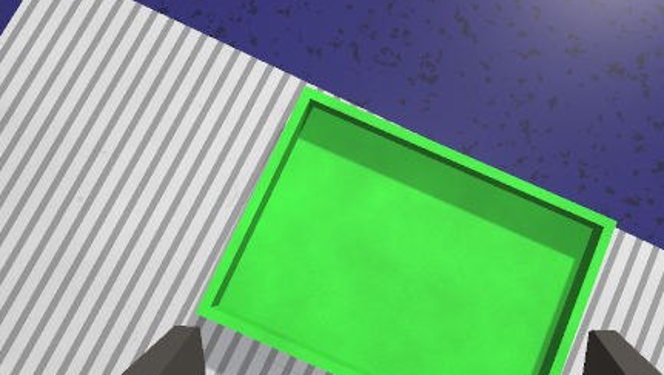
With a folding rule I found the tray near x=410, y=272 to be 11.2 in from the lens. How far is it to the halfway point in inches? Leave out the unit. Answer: 5.6
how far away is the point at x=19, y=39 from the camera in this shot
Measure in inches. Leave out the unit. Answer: 13.1
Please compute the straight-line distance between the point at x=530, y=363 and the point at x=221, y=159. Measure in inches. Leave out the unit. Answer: 8.9
